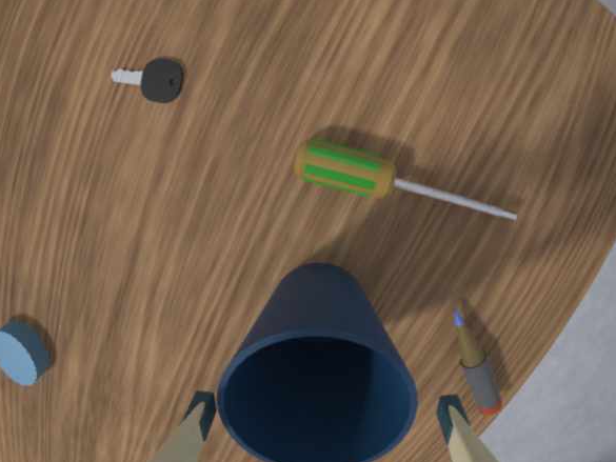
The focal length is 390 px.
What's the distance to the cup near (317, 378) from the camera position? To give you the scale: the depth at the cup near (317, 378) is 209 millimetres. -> 209 millimetres
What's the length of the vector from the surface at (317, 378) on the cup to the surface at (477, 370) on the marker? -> 105 millimetres
